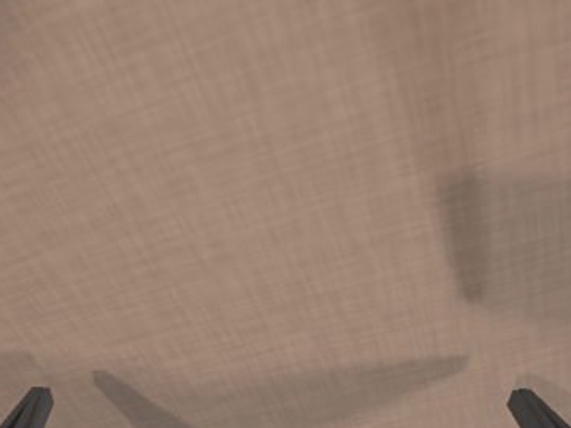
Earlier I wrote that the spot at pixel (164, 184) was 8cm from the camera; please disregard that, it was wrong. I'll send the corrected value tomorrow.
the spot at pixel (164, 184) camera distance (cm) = 9
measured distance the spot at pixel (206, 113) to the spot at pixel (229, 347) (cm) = 6
